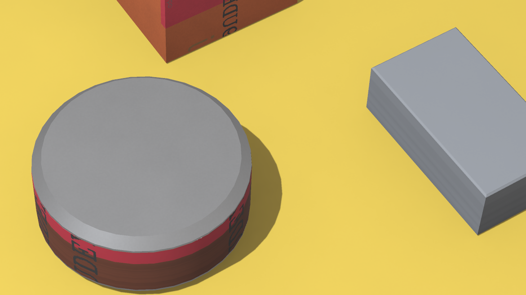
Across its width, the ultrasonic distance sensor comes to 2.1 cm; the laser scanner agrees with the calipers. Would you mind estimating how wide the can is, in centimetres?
approx. 8.3 cm
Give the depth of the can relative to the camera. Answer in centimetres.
approx. 64.9 cm
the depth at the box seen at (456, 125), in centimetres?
approx. 67.7 cm
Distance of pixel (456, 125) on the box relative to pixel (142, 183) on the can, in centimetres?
approx. 12.8 cm
